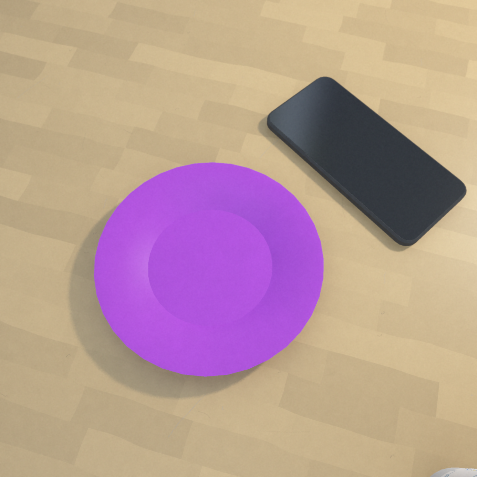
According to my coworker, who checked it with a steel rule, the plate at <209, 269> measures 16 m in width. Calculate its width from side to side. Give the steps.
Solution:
16 m can't be right, so I'll go by the picture.
Distance from the camera ≈ 31.9 cm
Edge pixels: (94, 269), (323, 269)
Apparent size = 323 − 94 = 229 px
Focal length ≈ 460 px
Physical size = distance from the camera × apparent size / focal length = 31.9 × 229 / 460 = 15.9 cm
